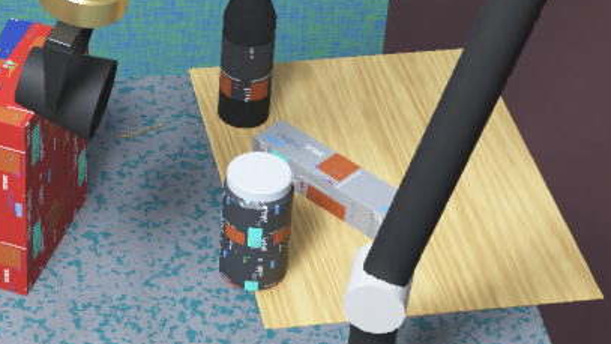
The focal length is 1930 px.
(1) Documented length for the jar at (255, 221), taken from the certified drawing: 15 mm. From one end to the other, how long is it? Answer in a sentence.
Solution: It looks closer to 15 cm, so I'd double-check that 15 mm.
